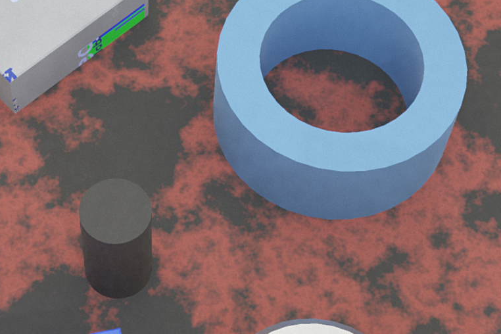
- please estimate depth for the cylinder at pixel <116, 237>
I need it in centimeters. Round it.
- 58 cm.
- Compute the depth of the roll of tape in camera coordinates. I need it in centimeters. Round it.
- 68 cm.
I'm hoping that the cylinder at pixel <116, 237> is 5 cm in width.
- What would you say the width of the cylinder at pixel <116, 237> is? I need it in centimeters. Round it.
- 3 cm.
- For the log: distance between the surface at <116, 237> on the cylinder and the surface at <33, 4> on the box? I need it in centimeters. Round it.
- 15 cm.
